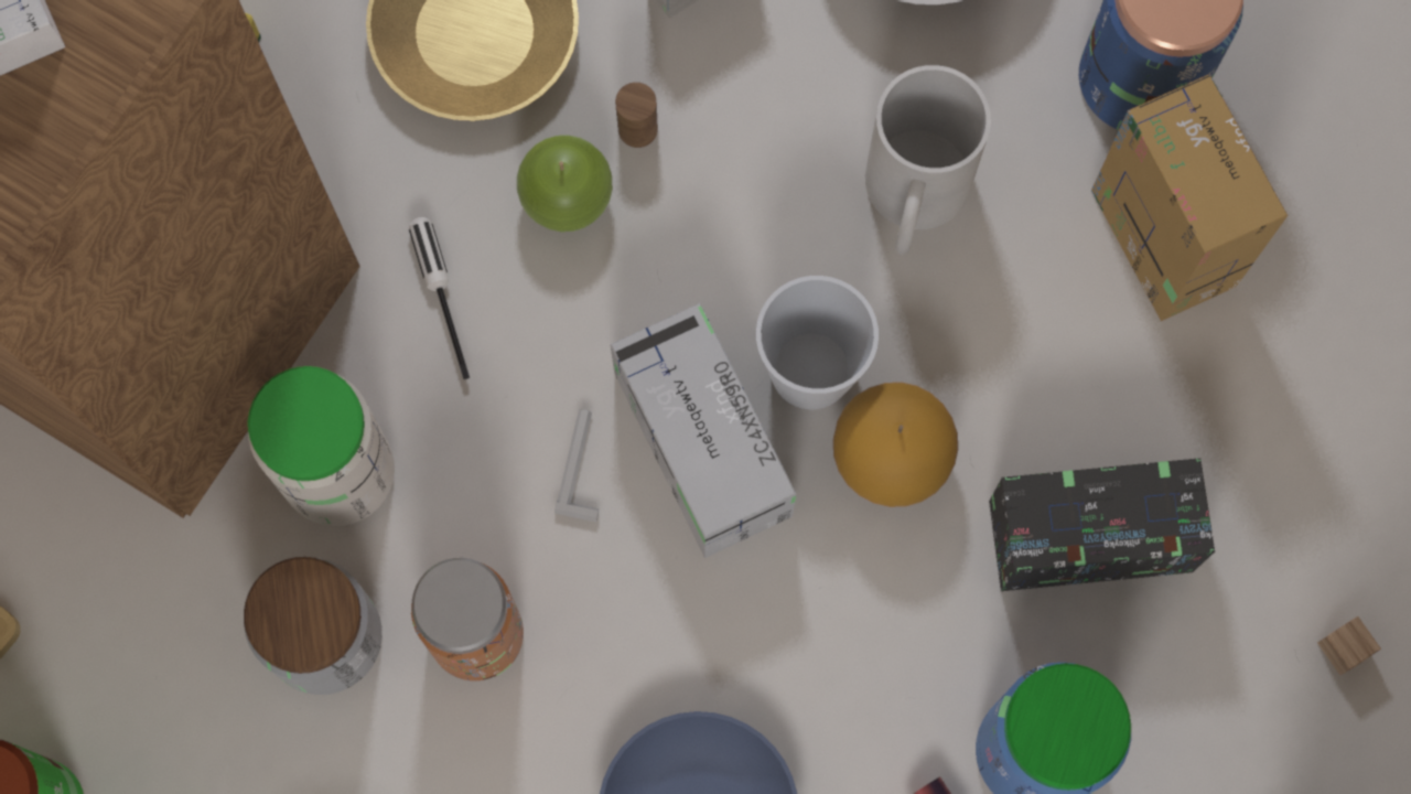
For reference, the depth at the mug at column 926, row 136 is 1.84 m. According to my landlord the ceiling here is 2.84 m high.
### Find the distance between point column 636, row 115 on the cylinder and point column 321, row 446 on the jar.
0.36 m

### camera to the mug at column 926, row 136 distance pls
1.84 m

